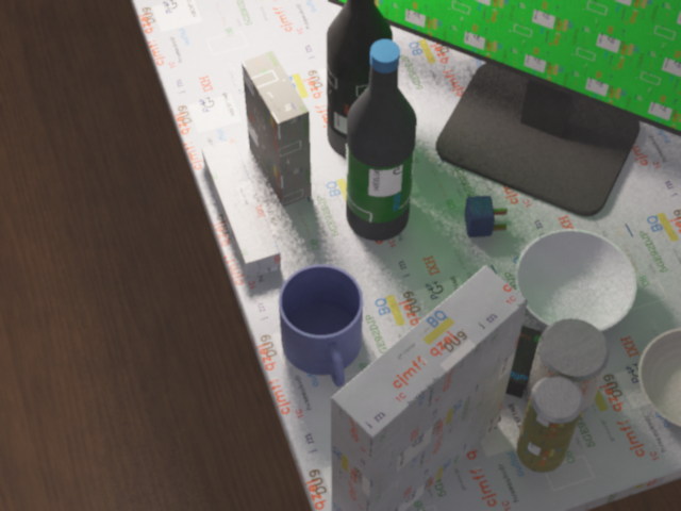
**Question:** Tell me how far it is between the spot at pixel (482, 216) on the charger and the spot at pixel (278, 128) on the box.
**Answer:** 0.26 m.

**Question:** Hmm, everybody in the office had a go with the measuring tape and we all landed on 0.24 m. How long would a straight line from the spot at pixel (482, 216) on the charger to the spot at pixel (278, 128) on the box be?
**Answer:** 0.24 m.

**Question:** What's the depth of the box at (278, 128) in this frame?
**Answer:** 1.37 m.

